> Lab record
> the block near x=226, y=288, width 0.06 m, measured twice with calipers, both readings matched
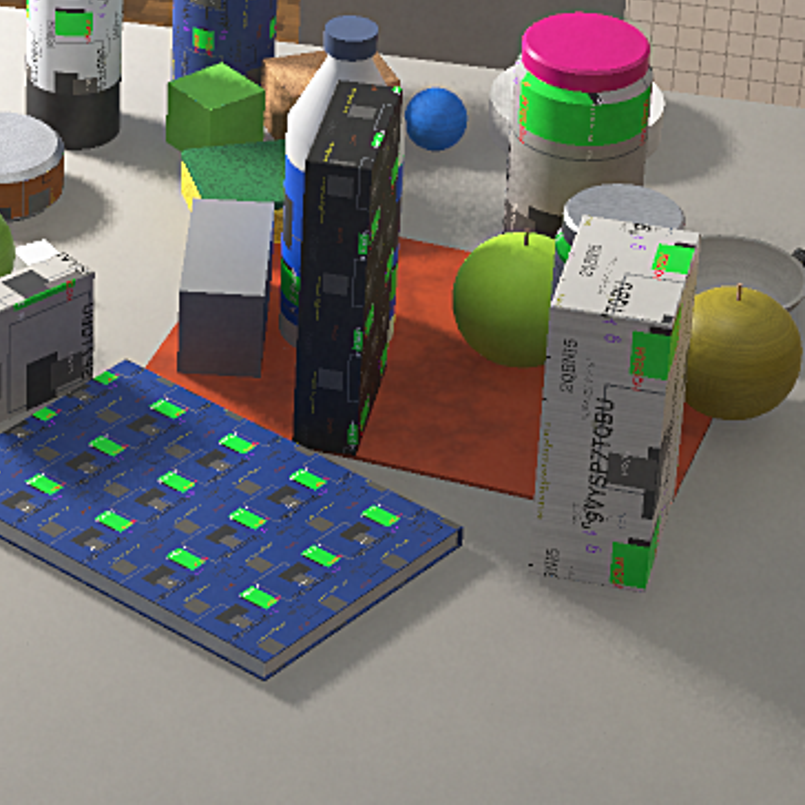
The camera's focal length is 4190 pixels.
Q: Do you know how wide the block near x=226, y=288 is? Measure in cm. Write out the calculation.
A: Physical span ≈ 6.0 cm (as stated)
So the width is 6.0 cm.
